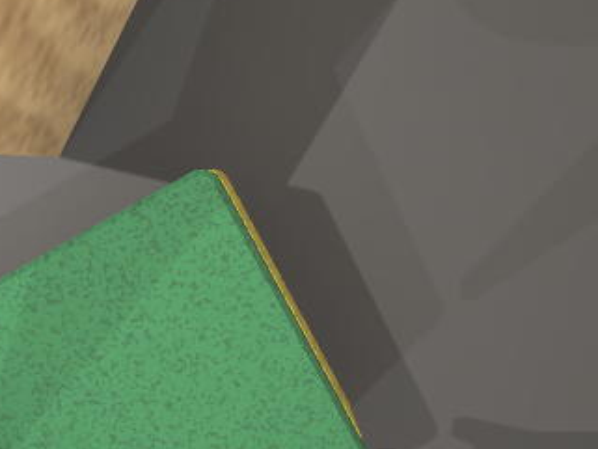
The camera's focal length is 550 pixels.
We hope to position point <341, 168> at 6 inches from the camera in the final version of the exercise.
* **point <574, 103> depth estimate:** 5 inches
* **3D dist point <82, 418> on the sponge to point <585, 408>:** 5 inches
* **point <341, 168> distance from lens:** 5 inches
